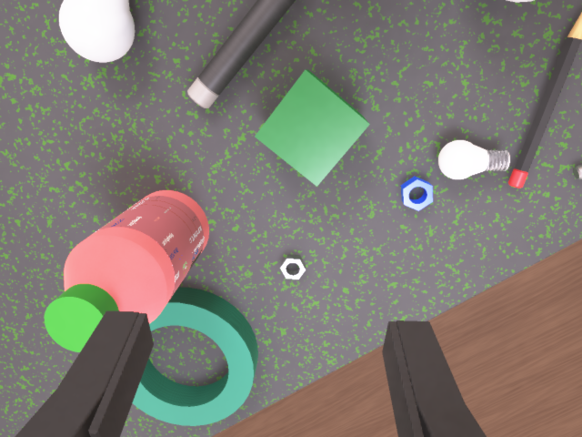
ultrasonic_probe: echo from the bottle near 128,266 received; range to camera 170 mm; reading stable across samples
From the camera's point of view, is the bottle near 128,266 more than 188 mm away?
no
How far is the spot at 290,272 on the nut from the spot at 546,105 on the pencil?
155 mm
